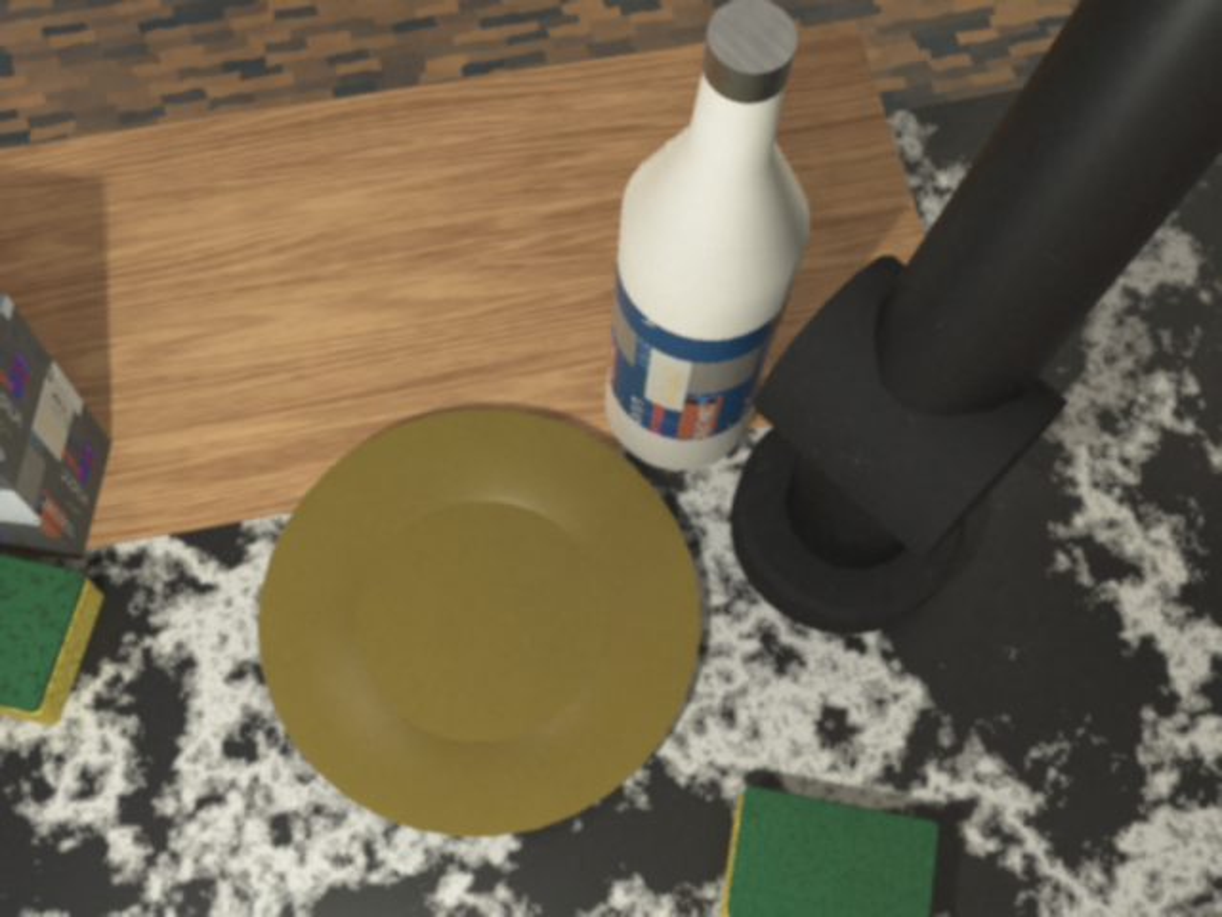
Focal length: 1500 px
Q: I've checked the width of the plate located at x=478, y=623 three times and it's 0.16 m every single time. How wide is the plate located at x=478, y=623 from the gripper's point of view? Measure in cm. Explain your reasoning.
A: Real size ≈ 16.0 cm (from the question)
So the width is 16.0 cm.
